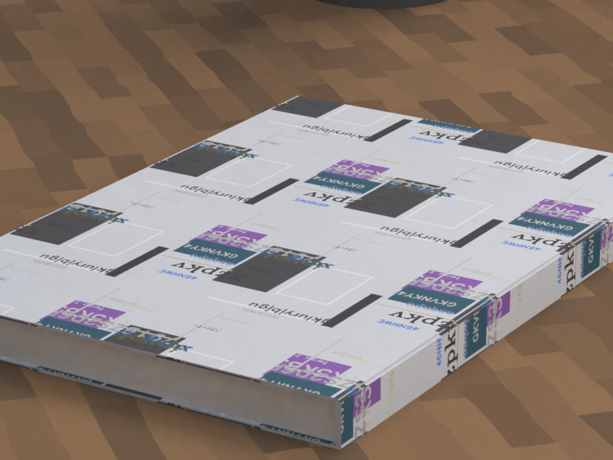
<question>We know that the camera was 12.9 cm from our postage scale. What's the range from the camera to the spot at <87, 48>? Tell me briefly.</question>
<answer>Measured from the camera, the spot at <87, 48> is 114.6 cm away.</answer>
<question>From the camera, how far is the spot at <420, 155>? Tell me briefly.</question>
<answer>The camera sees the spot at <420, 155> at a depth of 95.5 cm.</answer>
